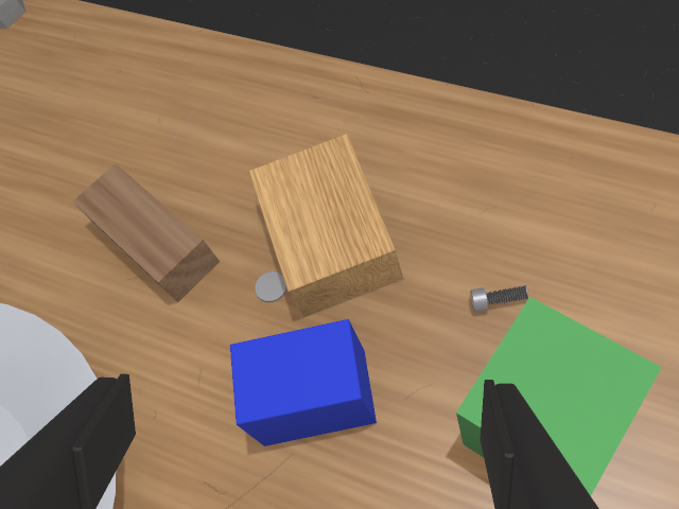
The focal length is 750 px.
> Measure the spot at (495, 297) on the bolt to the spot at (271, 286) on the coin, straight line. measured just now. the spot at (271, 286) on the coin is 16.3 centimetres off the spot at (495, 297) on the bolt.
16.3 centimetres
